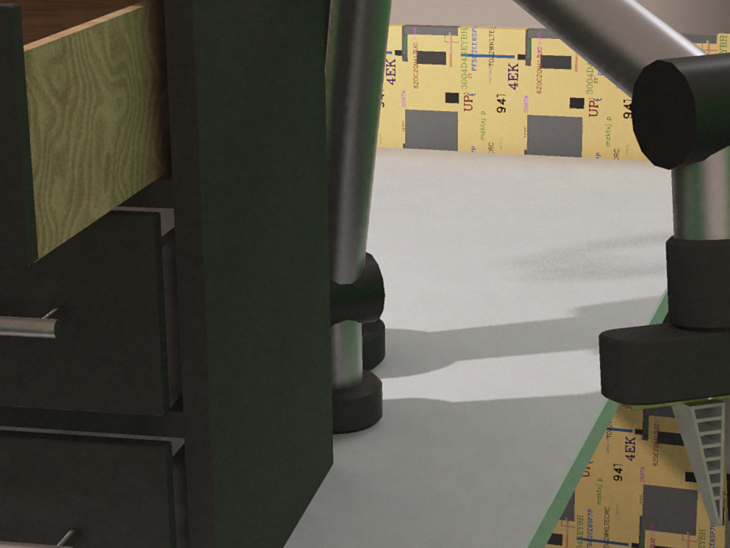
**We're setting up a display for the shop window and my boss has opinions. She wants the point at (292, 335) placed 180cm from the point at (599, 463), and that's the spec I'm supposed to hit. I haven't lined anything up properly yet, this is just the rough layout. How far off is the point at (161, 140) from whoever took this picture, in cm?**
98.5

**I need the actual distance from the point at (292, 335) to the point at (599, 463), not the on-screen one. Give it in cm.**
142.9

